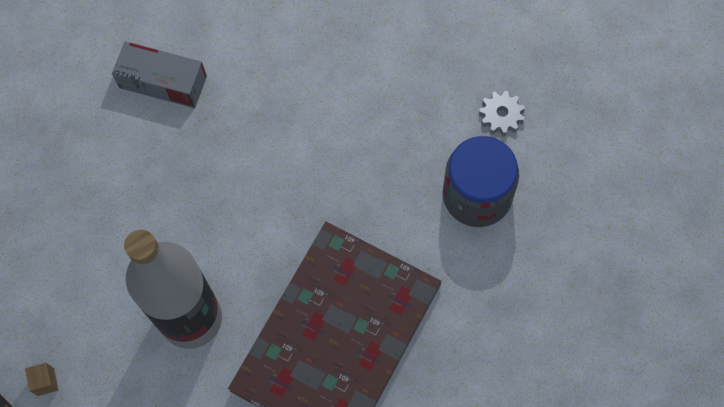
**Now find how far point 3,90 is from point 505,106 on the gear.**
64.2 cm

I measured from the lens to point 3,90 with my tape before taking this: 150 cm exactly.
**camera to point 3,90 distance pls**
150 cm

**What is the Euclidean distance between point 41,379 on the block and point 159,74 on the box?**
39.6 cm

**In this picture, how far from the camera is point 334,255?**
139.8 cm

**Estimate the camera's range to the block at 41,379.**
134.1 cm

